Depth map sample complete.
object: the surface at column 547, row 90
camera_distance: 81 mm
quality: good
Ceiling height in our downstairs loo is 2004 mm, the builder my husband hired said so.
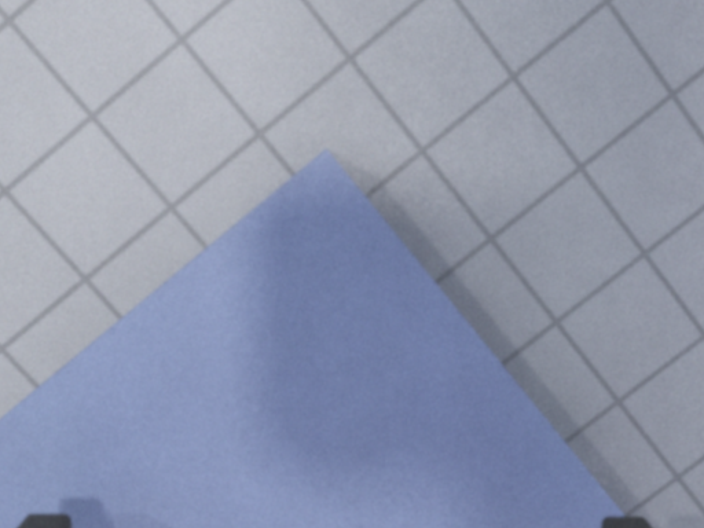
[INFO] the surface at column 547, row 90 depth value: 81 mm.
